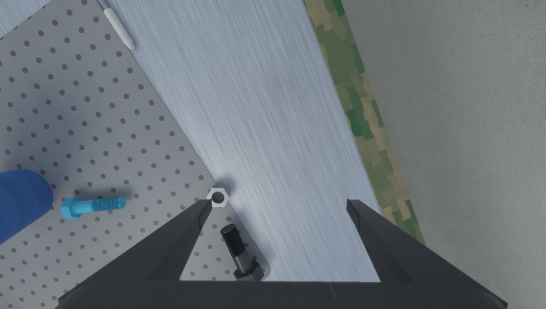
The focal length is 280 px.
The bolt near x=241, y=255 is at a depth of 270 mm.
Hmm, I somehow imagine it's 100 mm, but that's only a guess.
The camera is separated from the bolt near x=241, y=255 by 270 mm.
